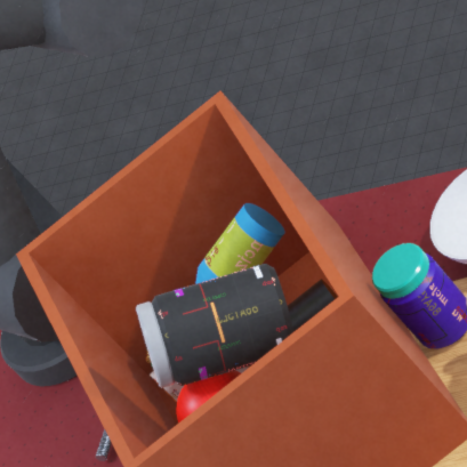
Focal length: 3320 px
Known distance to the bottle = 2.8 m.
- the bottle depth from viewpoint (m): 2.8
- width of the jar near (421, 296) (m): 0.05
